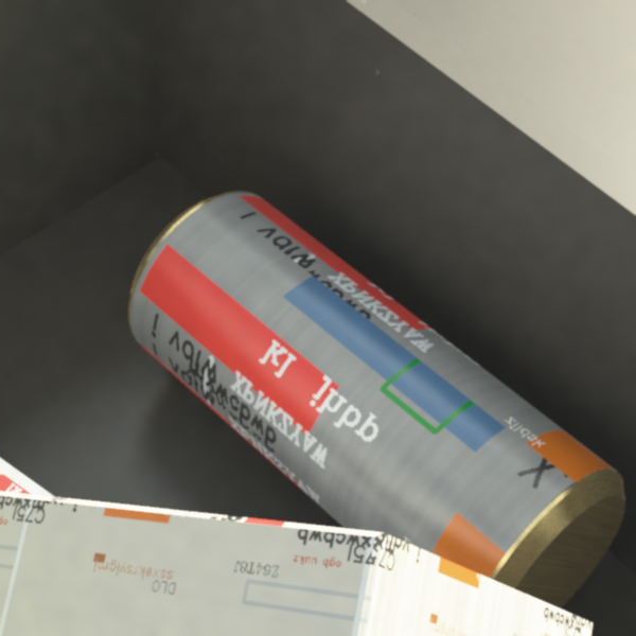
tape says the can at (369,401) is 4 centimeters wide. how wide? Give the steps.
True size ≈ 4.0 cm (your figure)
No estimate is needed, so the answer is 4.0 cm.
